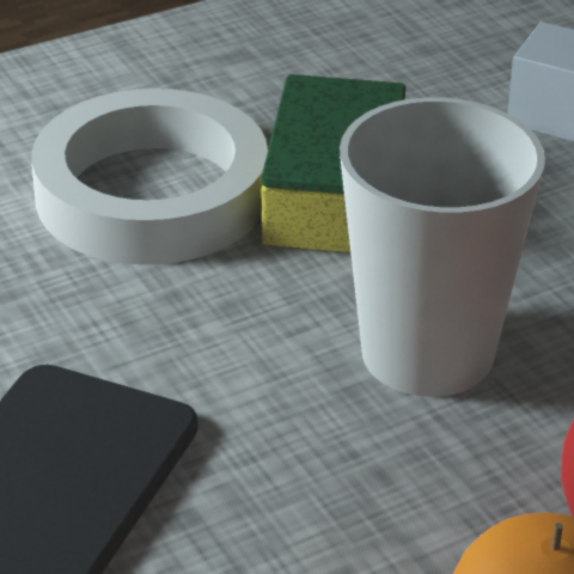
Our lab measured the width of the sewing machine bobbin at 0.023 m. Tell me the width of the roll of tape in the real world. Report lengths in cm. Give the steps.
Depth ≈ 78.6 cm
Endpoints: (34, 176), (261, 176)
Apparent size = 261 − 34 = 227 px
Focal length ≈ 1790 px
Actual size = depth × apparent size / focal length = 78.6 × 227 / 1790 = 10.0 cm
